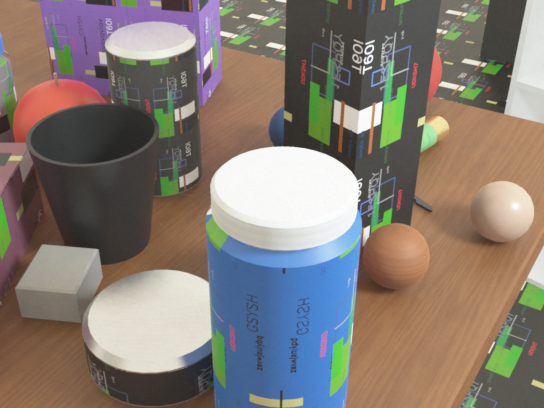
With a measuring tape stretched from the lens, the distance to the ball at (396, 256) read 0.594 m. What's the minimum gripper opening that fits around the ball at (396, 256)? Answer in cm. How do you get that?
Distance from the camera ~ 59.4 cm, as given
Endpoints: (372, 279), (419, 232)
Size in the image = sqrt((419 - 372)**2 + (279 - 232)**2) = 66 px
Focal length ~ 750 px
Real size = distance from the camera * size in the image / focal length = 59.4 * 66 / 750 = 5.2 cm
